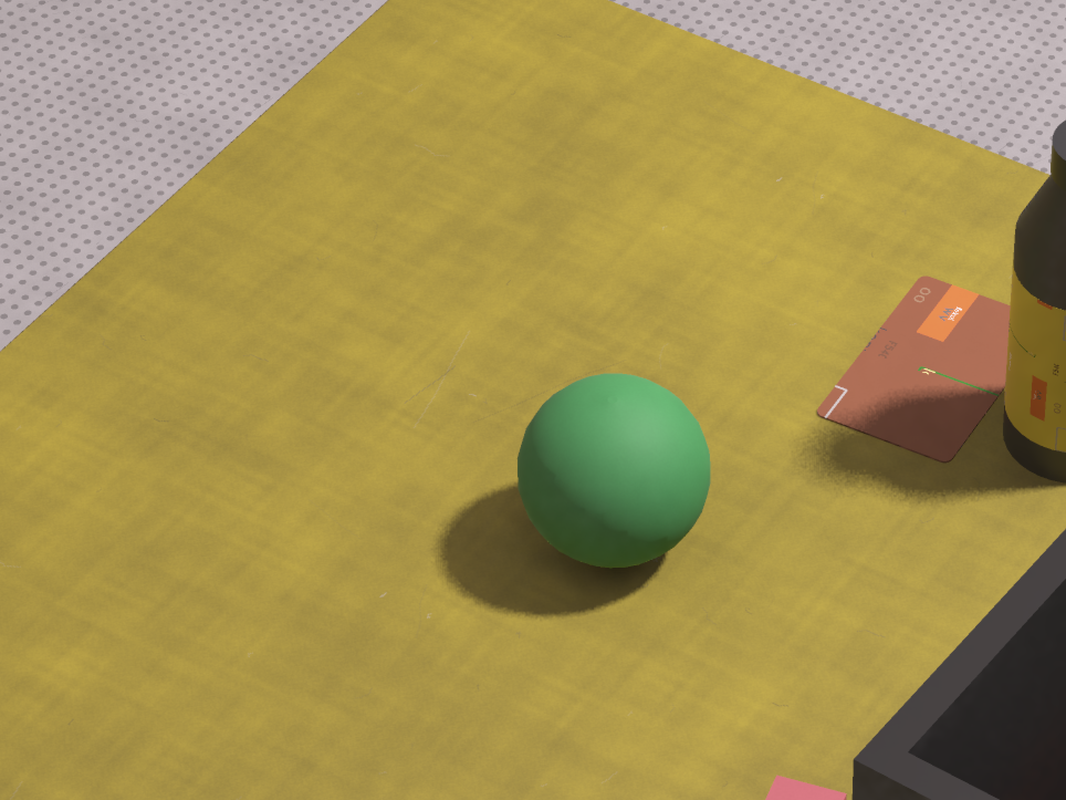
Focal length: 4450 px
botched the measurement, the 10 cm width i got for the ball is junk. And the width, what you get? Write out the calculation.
Distance ≈ 151.3 cm
Opposite edges: (518, 470), (710, 470)
Size in pixels = 710 − 518 = 192 px
Actual size = distance × size in pixels / focal length = 151.3 × 192 / 4450 = 6.5 cm
